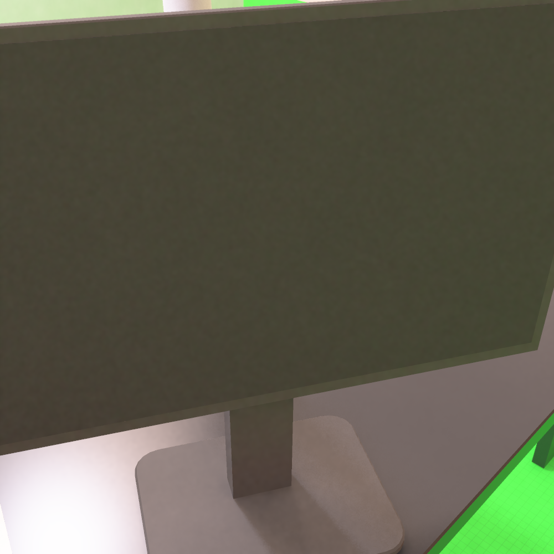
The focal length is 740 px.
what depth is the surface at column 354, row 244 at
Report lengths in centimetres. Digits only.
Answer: 53.7
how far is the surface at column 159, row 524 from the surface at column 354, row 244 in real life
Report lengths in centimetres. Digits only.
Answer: 30.8
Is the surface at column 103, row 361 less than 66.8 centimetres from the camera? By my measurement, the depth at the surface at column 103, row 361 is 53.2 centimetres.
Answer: Yes.
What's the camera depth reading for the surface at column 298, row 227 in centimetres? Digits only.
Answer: 51.6
